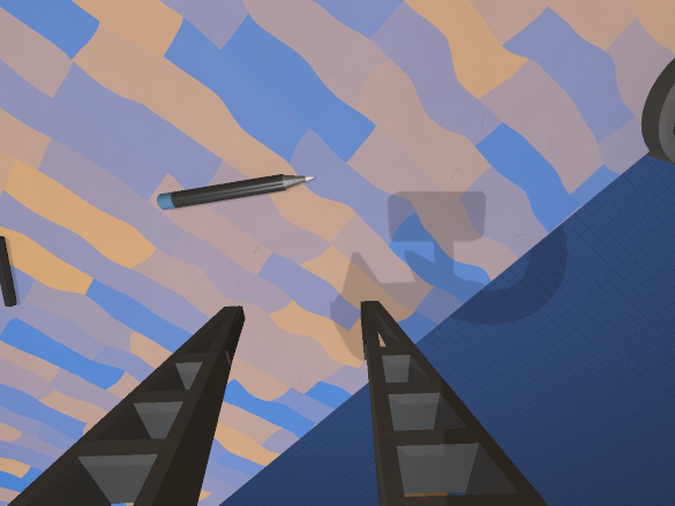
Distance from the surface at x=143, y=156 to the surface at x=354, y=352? 254 mm.
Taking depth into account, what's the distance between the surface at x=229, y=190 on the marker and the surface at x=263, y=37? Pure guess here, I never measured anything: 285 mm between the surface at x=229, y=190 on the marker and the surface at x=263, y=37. 107 mm.
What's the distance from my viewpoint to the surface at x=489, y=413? 1690 mm.
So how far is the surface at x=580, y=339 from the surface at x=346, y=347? 1494 mm.
